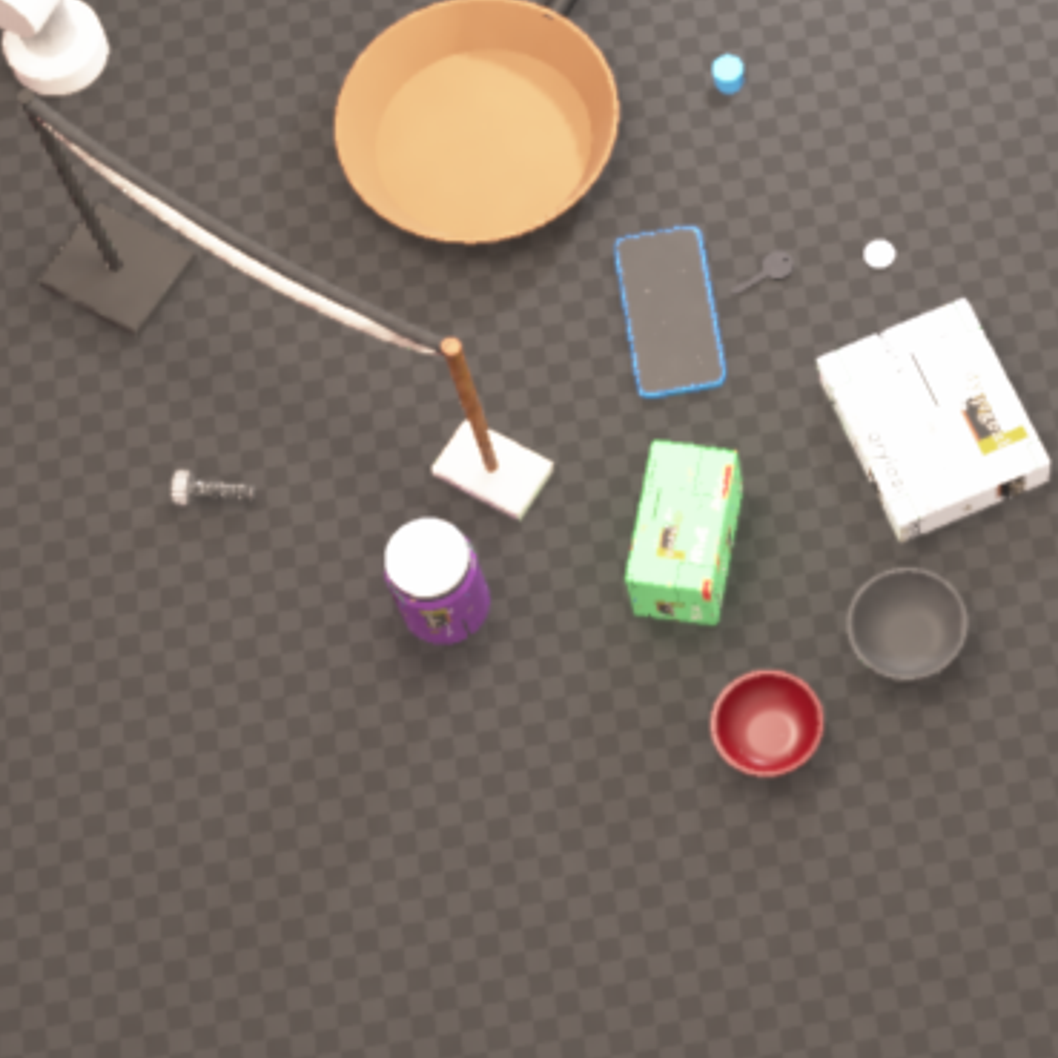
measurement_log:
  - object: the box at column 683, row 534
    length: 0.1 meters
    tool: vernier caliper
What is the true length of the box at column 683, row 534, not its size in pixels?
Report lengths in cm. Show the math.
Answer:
True span = 10.0 cm, as given
There's nothing to calculate: the length is 10.0 cm.
